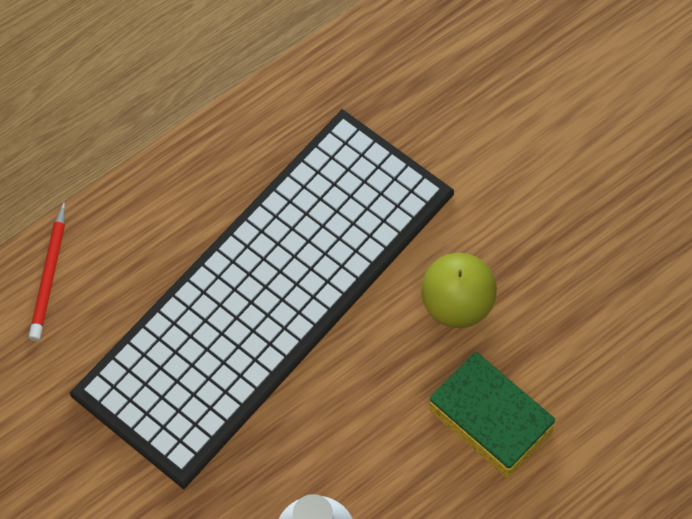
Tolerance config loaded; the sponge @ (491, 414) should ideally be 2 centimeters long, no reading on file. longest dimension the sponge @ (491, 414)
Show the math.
Distance ≈ 164.4 cm
Endpoints: (449, 377), (534, 450)
Size in the image = √((534 - 449)² + (450 - 377)²) = 112 px
Focal length ≈ 1980 px
True size = distance × size in the image / focal length = 164.4 × 112 / 1980 = 9.3 cm
